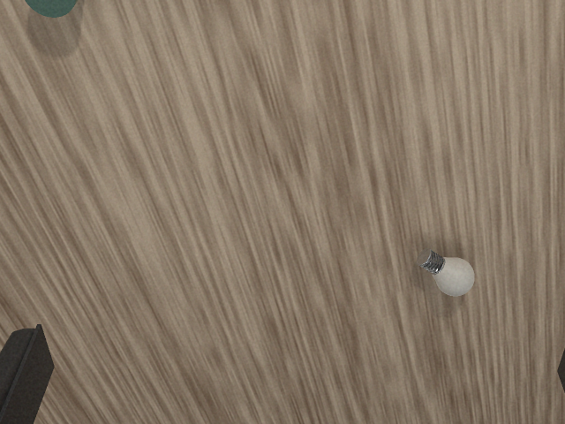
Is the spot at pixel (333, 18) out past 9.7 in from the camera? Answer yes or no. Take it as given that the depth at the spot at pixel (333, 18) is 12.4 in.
yes
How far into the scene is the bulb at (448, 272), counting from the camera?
15 in from the camera.
